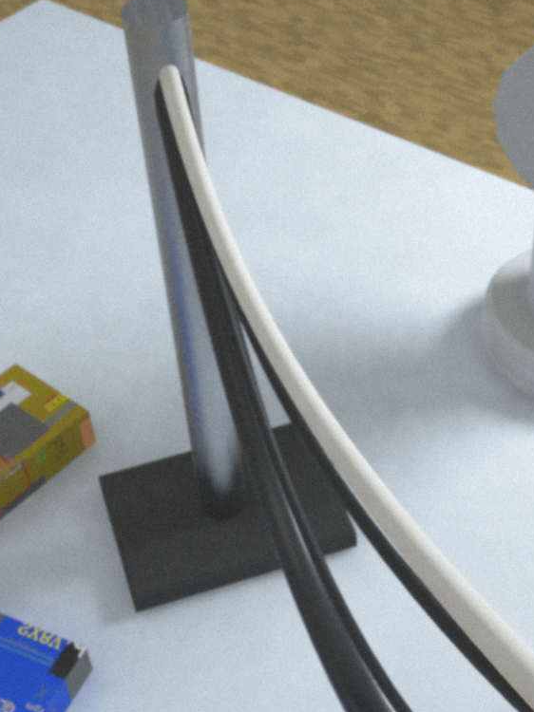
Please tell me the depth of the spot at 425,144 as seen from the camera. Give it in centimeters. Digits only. 240.8
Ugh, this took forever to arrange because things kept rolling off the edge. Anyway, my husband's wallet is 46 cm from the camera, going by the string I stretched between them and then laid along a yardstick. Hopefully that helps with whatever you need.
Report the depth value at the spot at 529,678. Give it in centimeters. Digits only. 21.7
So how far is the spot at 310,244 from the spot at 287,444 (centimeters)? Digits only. 19.4
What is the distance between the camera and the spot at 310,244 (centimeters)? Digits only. 81.7
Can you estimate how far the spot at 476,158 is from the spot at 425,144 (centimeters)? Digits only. 10.9
